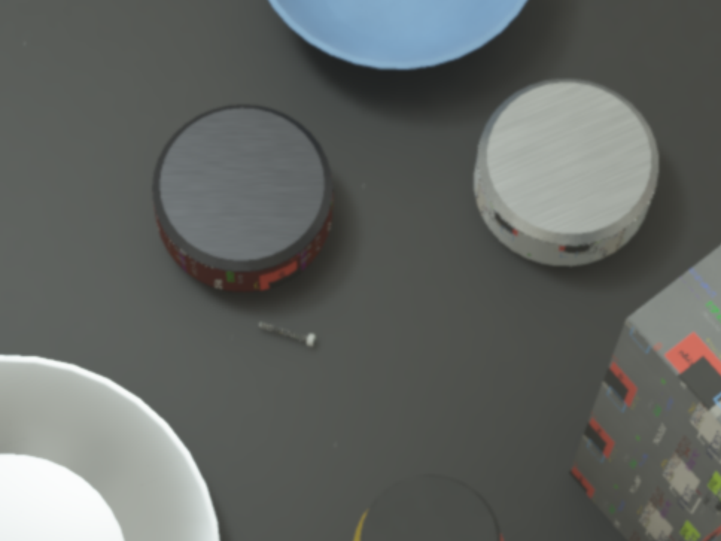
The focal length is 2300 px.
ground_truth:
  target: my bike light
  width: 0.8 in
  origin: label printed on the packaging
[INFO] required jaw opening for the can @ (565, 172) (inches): 3.3
